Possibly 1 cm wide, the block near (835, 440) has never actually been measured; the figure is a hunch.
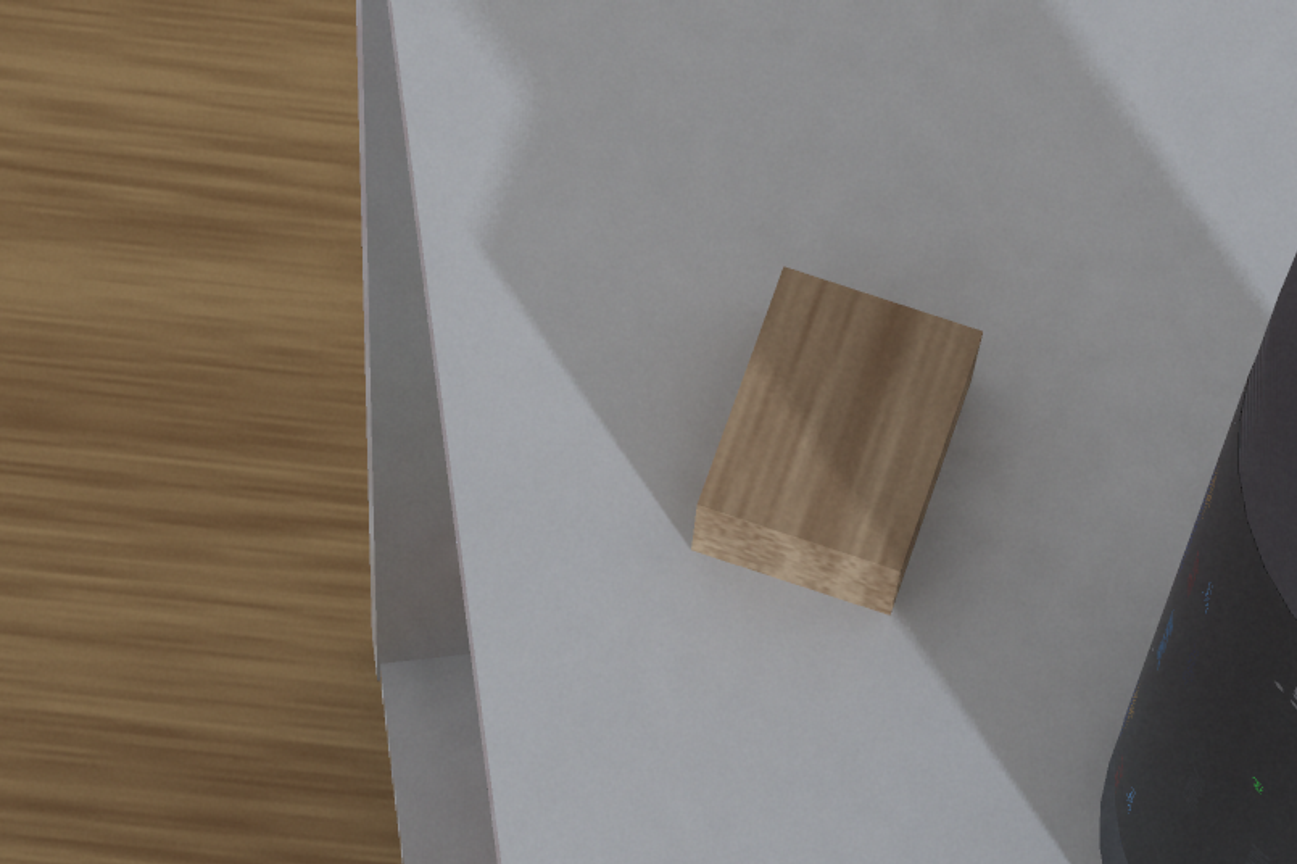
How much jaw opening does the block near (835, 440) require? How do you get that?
Depth ≈ 60.3 cm
Edges: (733, 404), (937, 475)
Apparent span = √((937 - 733)² + (475 - 404)²) = 216 px
Focal length ≈ 5260 px
Real span = depth × apparent span / focal length = 60.3 × 216 / 5260 = 2.5 cm
